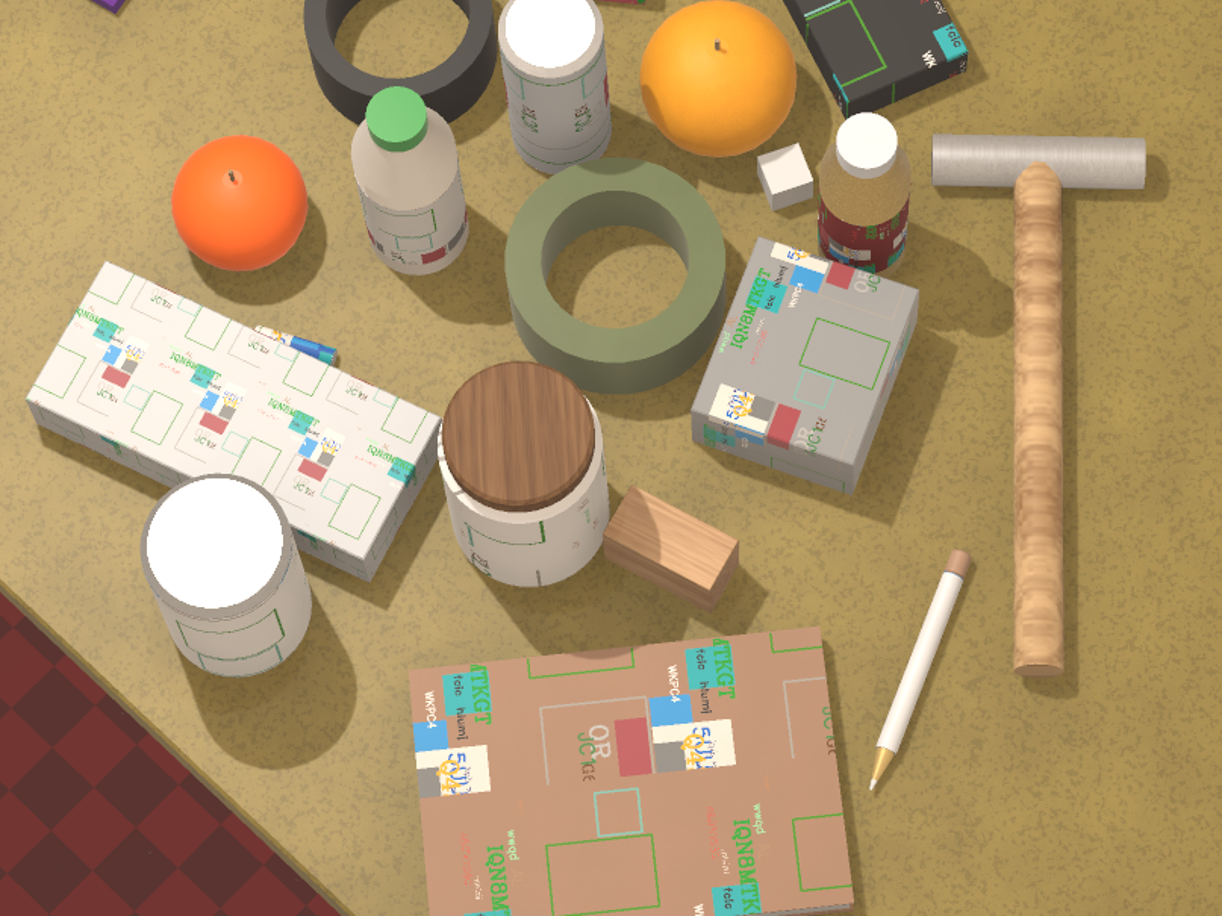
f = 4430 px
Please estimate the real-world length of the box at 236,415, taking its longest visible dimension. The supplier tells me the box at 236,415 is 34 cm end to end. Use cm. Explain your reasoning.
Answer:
Real size ~ 34.0 cm (given)
So the length is 34.0 cm.
